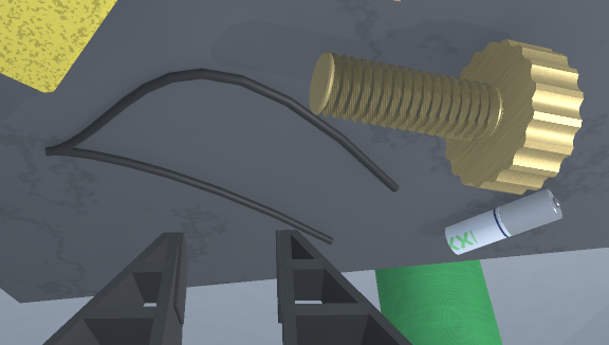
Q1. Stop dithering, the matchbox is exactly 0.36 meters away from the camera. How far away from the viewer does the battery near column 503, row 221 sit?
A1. 0.268 meters

